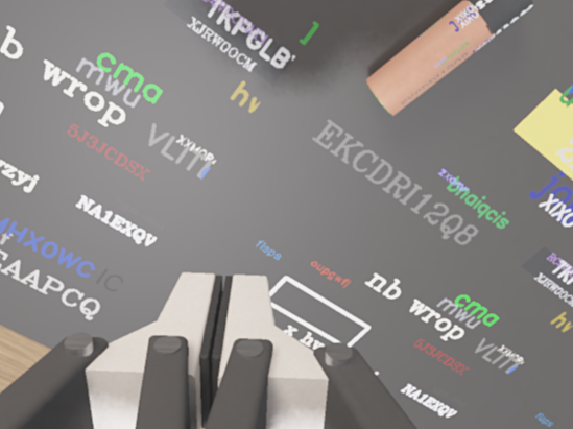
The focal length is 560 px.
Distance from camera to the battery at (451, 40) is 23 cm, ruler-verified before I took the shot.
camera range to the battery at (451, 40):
23 cm
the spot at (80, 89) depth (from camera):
25.5 cm
